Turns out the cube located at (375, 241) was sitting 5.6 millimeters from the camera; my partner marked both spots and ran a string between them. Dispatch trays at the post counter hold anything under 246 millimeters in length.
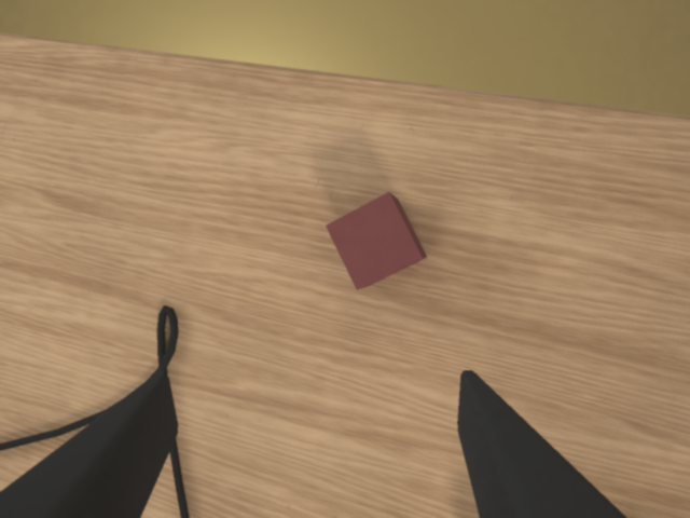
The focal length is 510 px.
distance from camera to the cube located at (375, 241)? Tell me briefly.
That 5.6 millimeters doesn't fit this picture. I'd estimate 179 millimeters.
